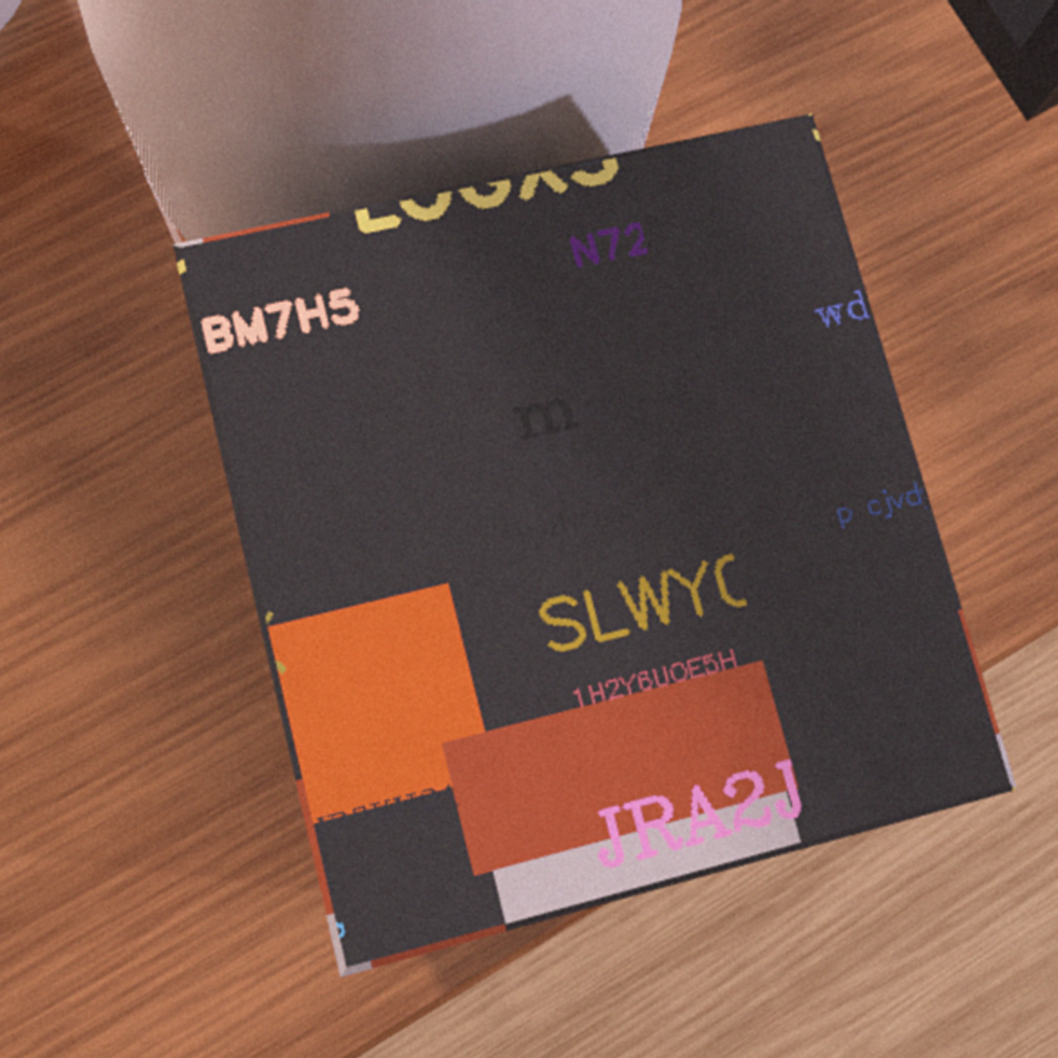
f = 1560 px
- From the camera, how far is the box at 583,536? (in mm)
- Approx. 163 millimeters
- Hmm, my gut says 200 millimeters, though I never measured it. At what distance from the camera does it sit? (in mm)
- Approx. 163 millimeters
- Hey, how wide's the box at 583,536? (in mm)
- Approx. 71 millimeters
